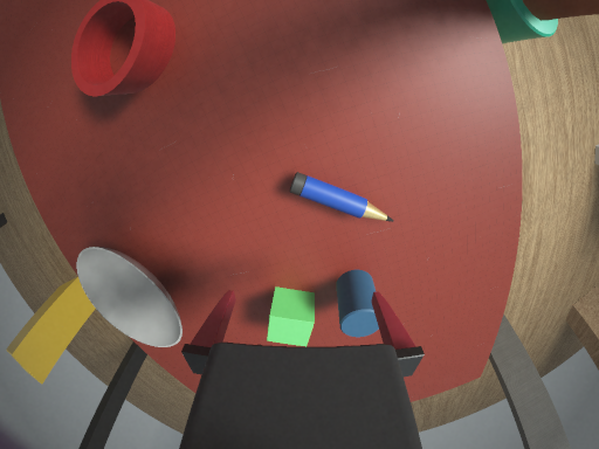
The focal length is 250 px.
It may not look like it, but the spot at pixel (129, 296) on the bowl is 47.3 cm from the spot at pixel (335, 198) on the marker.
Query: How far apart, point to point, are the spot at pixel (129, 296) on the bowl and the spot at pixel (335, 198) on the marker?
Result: 47.3 cm
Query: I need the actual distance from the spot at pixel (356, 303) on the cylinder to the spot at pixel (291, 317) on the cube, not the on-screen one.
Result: ~9.5 cm
